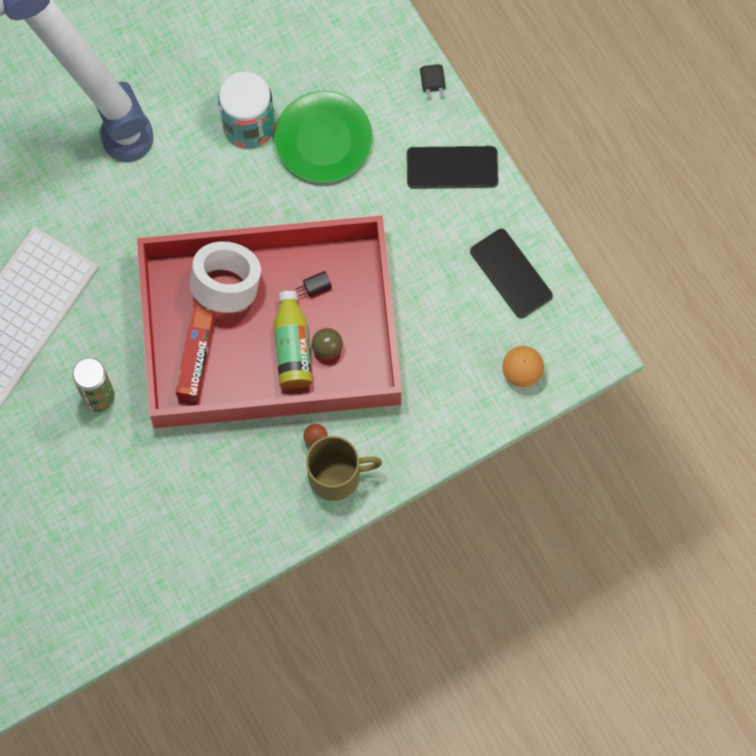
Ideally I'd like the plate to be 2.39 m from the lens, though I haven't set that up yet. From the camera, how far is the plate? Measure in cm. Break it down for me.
True span ≈ 16.2 cm
Edge pixels: (274, 136), (372, 136)
Span in the image = 372 - 274 = 98 px
Focal length ≈ 2340 px
Distance from the camera = focal length × true span / span in the image = 2340 × 16.2 / 98 = 386.8 cm
